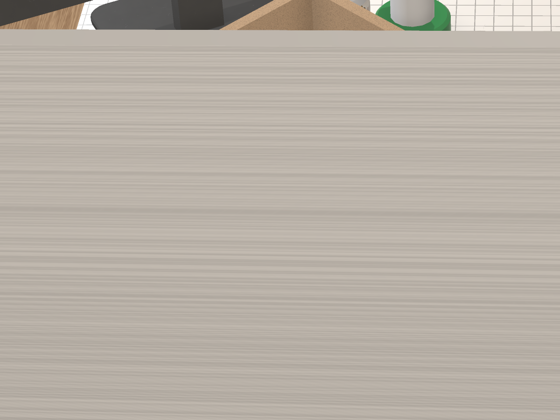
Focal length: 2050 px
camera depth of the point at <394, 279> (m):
1.6
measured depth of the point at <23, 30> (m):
1.5
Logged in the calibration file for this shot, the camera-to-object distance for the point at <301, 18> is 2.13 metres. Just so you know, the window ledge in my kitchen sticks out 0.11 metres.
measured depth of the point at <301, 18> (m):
2.13
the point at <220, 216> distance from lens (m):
1.57
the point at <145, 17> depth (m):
2.48
